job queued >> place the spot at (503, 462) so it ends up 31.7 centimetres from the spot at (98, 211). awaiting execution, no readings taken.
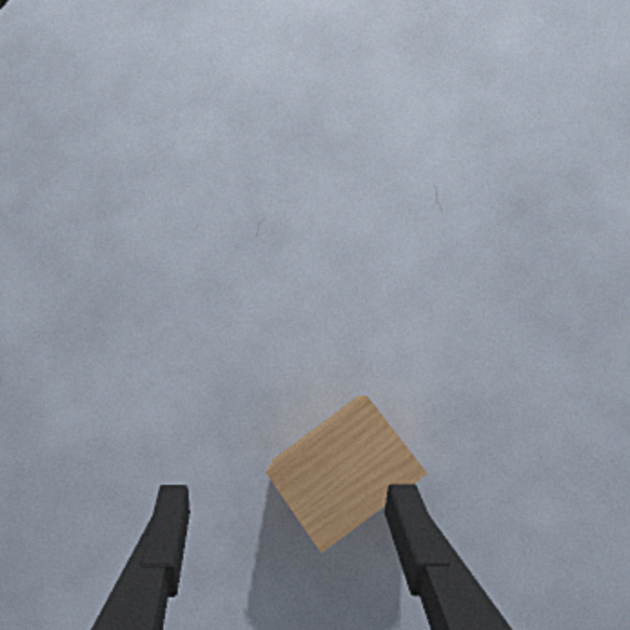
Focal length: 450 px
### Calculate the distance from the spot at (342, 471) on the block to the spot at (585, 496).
Approx. 12.1 centimetres.

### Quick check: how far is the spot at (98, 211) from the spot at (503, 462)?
Approx. 25.5 centimetres.

